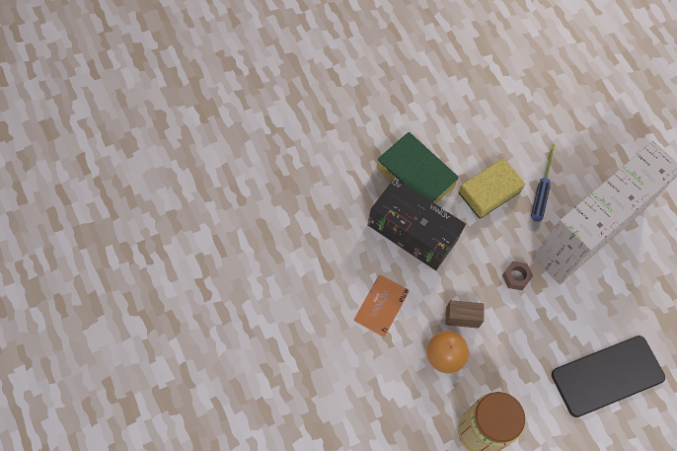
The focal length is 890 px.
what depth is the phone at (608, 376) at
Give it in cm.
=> 133.2 centimeters
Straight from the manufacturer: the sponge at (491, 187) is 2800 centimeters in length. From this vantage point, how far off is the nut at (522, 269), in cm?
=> 139.2 centimeters
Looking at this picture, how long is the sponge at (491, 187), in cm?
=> That 2800 centimeters doesn't fit this picture. I'd estimate 9.4 centimeters.
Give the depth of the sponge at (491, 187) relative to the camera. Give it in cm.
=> 142.5 centimeters
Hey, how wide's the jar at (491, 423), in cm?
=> 7 centimeters
